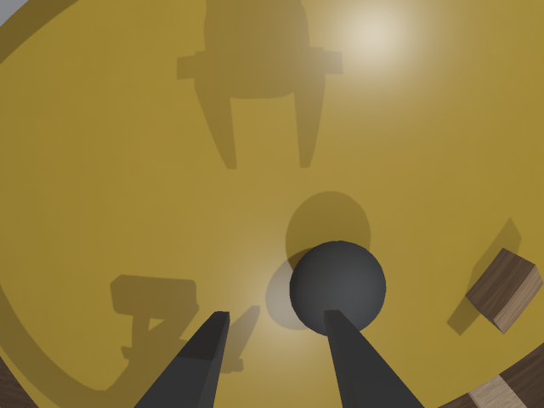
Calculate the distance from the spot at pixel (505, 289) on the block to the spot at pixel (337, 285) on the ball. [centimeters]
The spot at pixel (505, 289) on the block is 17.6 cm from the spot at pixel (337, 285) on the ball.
17.6 cm

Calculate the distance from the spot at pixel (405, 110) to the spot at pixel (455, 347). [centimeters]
around 25.4 cm

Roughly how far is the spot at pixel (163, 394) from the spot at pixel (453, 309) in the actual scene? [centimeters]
around 27.1 cm

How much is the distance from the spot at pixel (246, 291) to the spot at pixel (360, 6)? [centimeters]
around 24.7 cm

